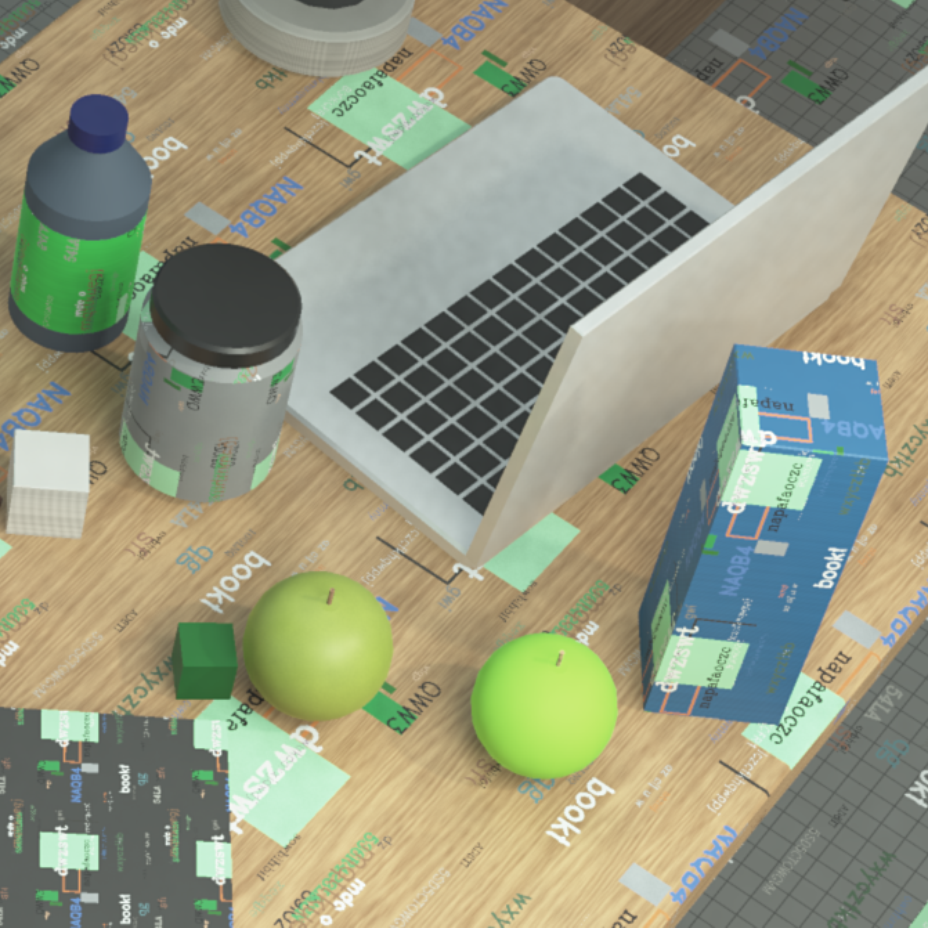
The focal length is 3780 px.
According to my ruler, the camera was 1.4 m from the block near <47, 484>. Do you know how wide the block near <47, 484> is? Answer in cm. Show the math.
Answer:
Depth = 140.0 cm (as stated)
Endpoints: (7, 481), (87, 487)
Span in pixels = √((87 - 7)² + (487 - 481)²) = 80 px
Physical span = depth · span in pixels / focal length = 140.0 · 80 / 3780 = 3.0 cm
